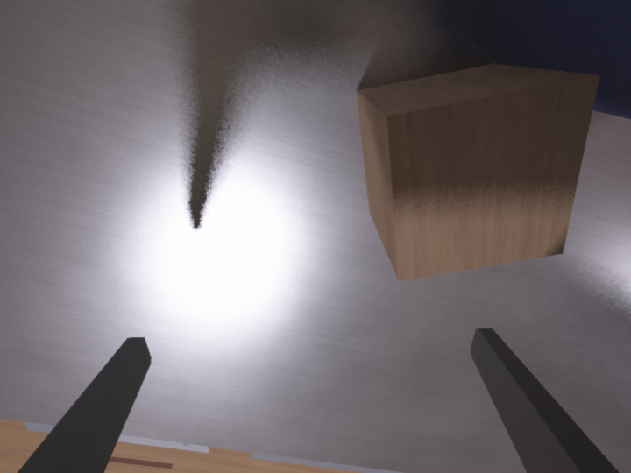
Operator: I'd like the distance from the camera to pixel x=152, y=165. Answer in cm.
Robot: 11.1 cm
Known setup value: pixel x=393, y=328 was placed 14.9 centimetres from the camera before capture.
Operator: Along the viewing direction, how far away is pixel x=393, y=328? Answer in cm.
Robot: 14.9 cm
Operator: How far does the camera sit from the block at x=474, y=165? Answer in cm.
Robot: 7.2 cm
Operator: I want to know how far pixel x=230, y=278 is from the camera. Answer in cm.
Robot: 13.2 cm
